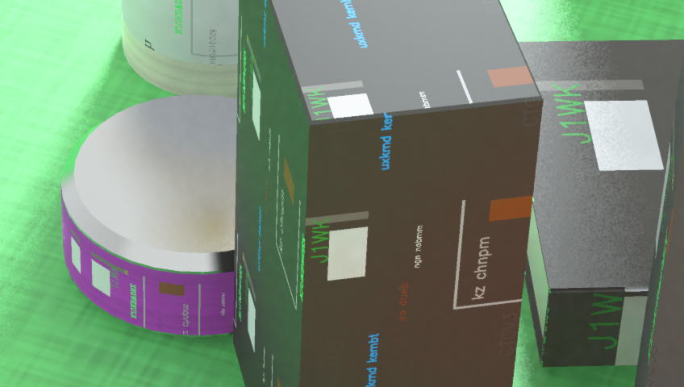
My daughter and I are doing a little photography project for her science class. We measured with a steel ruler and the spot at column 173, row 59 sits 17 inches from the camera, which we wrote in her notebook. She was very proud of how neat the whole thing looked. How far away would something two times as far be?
34 inches
